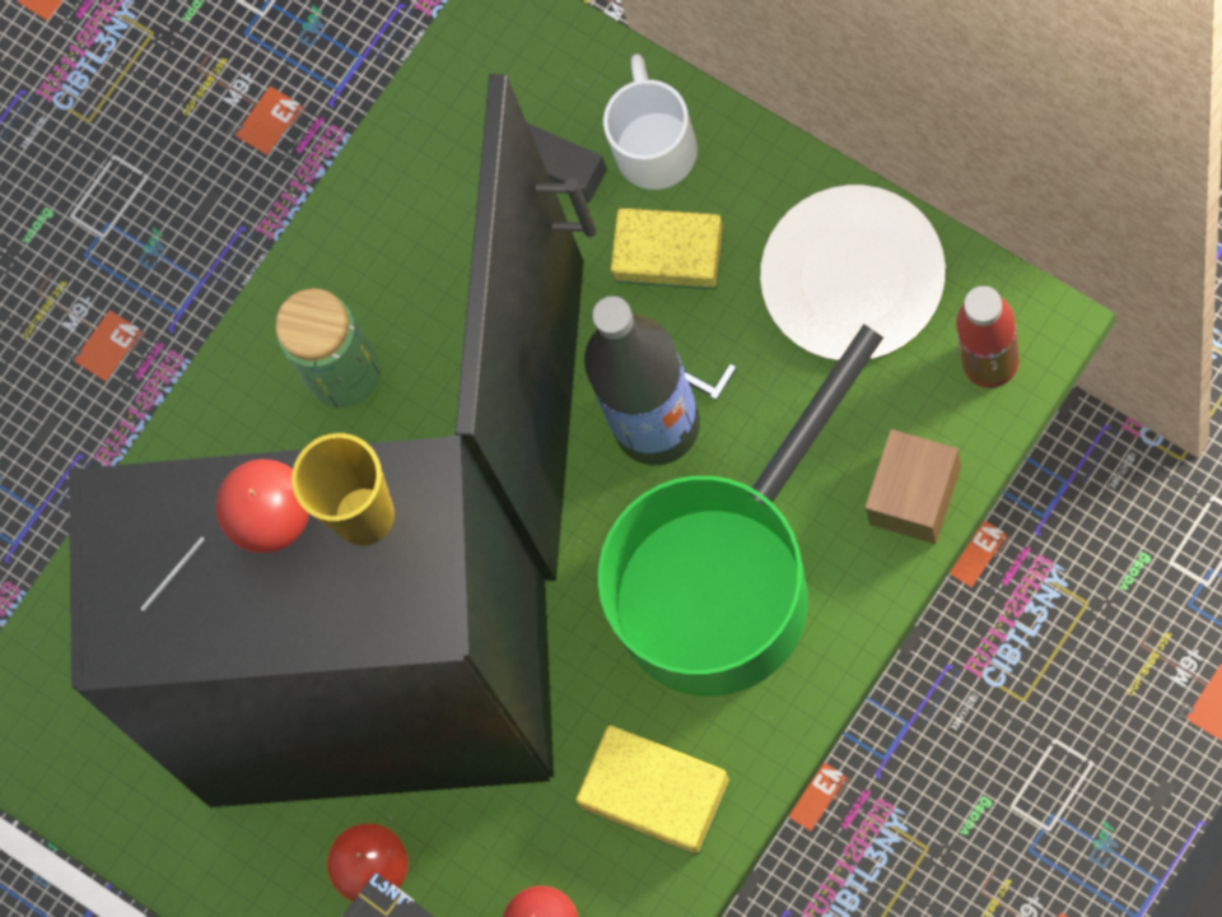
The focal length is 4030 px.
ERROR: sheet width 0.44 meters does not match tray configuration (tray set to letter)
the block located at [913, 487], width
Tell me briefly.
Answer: Maybe 0.07 meters.
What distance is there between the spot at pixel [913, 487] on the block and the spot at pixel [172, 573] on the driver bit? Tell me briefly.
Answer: I get 0.68 meters.
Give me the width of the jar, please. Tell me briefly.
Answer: It's about 0.06 meters across.
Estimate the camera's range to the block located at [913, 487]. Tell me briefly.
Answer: Close to 3.39 meters.
